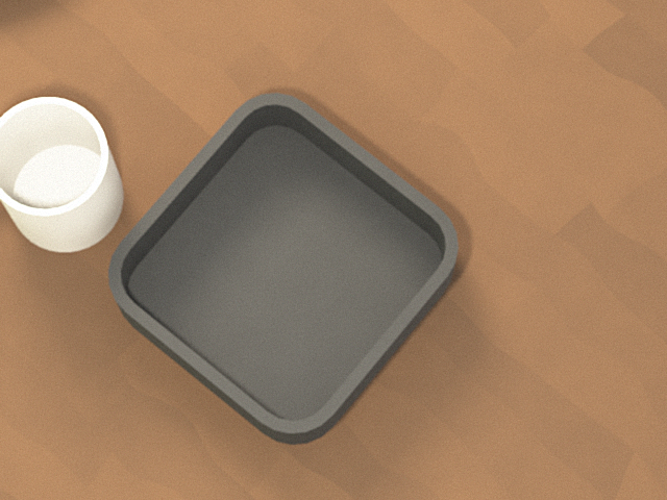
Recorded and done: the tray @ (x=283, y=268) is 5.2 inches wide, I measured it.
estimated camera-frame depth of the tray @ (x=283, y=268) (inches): 37.5
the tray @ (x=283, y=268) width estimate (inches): 5.2
